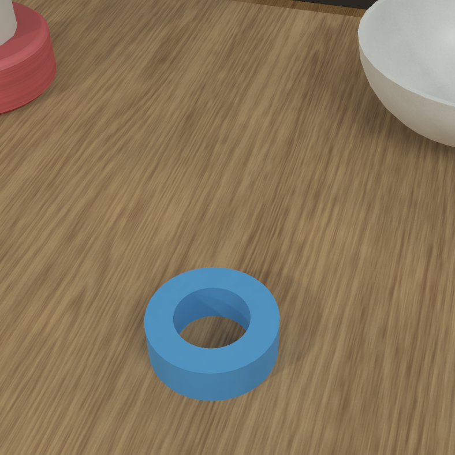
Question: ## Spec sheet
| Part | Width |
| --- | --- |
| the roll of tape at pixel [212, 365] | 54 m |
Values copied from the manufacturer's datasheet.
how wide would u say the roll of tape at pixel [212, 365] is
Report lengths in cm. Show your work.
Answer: 54 m can't be right, so I'll go by the picture.
Distance ≈ 30.6 cm
Endpoints: (145, 334), (278, 334)
Size in pixels = 278 - 145 = 133 px
Focal length ≈ 760 px
Actual size = distance · size in pixels / focal length = 30.6 · 133 / 760 = 5.4 cm
